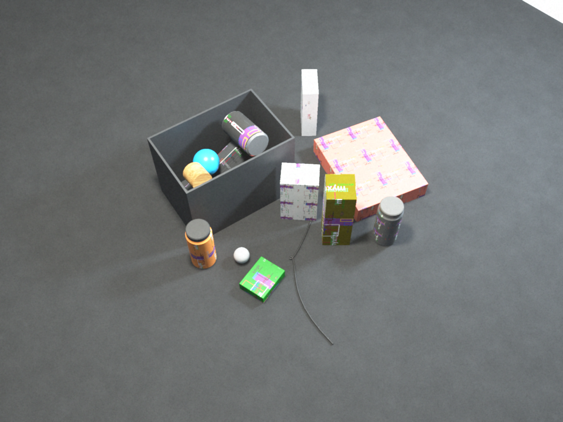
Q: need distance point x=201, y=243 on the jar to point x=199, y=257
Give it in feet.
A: 0.2 feet
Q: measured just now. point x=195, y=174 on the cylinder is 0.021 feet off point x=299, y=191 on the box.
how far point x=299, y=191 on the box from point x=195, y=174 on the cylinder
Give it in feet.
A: I think there's been a mix-up: it looks like 0.8 feet, not 0.021 feet.
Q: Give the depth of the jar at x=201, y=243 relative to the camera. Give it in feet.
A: 4.9 feet
